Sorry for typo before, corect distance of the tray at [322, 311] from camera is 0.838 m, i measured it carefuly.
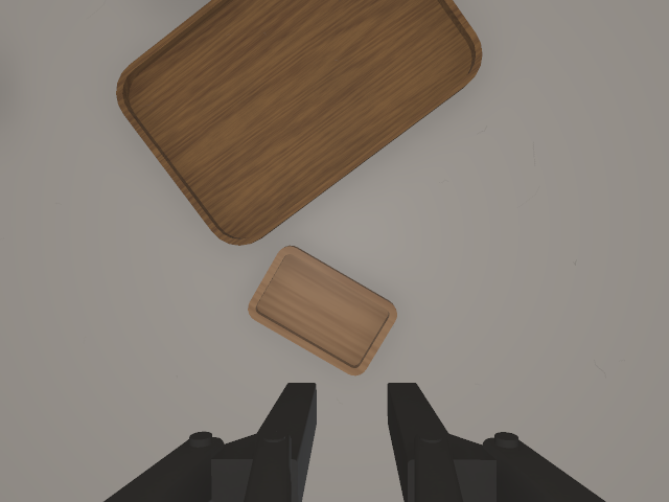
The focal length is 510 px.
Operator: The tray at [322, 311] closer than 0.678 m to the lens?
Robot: no
